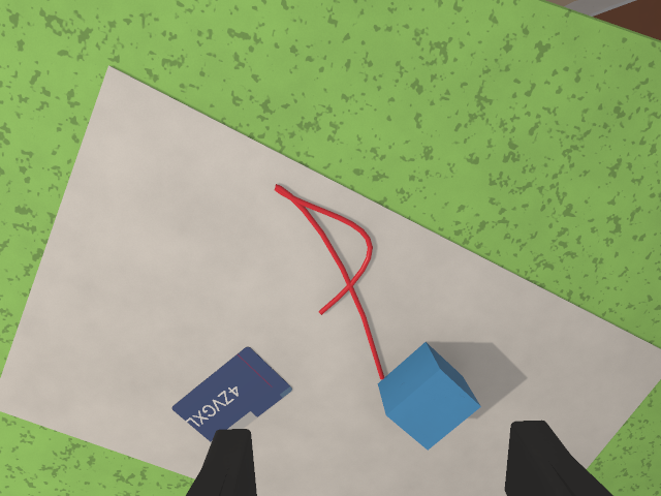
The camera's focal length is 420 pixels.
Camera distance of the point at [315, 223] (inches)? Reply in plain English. Estimated at 11.7 in.
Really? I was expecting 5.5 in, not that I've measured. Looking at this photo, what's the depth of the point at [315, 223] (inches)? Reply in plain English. That's 11.7 in.
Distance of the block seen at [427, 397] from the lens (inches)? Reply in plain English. 11.9 in or so.
